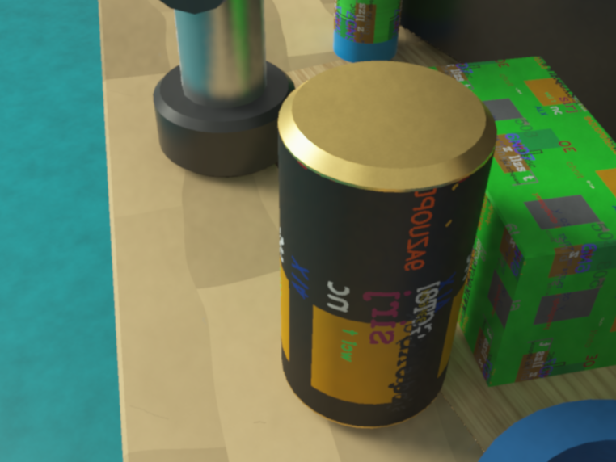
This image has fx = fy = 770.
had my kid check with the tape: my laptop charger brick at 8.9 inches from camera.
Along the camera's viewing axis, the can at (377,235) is 8.7 inches out.
